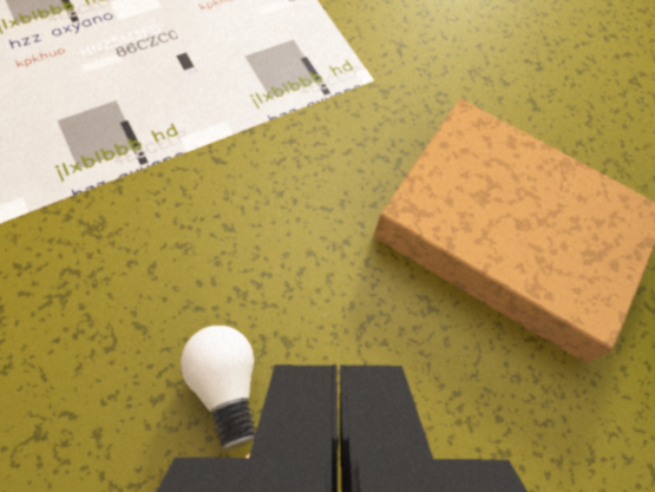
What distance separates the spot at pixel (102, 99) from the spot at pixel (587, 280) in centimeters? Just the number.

22.6

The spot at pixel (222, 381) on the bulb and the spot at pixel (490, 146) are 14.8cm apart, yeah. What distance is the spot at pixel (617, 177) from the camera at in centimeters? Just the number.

27.7

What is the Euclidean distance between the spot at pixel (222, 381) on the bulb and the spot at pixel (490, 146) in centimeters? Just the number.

14.8

